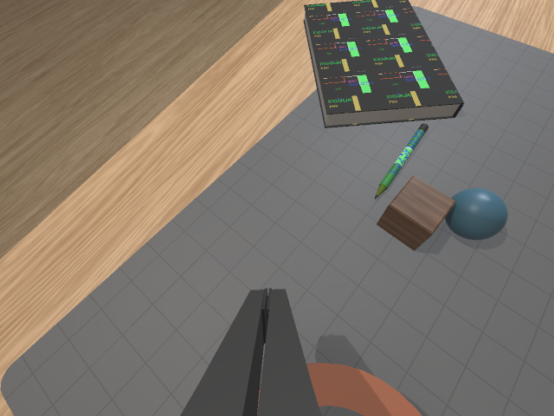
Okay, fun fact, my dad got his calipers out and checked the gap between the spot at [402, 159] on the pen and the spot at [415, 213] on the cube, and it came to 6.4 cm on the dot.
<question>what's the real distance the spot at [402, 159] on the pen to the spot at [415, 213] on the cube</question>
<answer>6.4 cm</answer>
